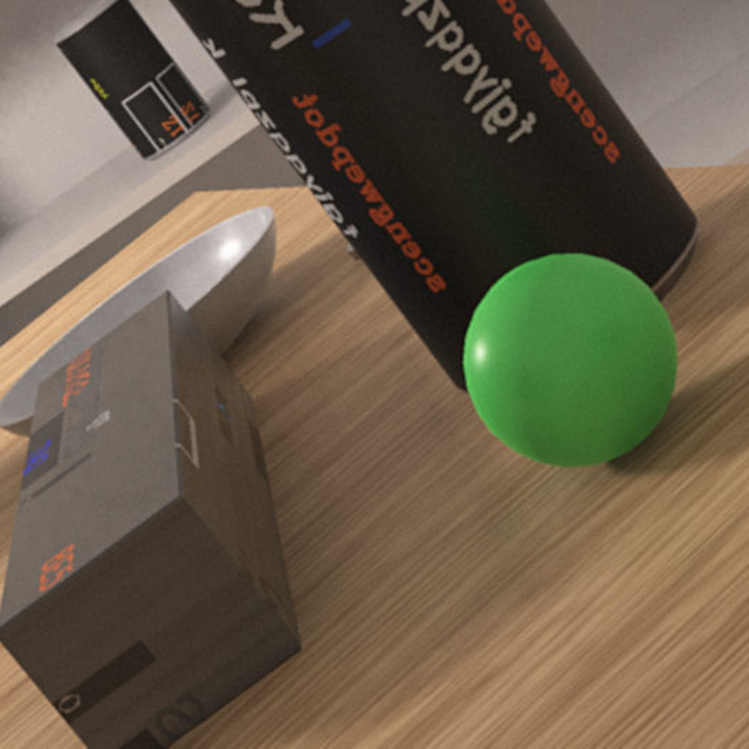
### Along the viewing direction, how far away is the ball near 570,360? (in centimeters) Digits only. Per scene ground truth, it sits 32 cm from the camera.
32

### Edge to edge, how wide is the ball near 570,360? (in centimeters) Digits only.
3.1

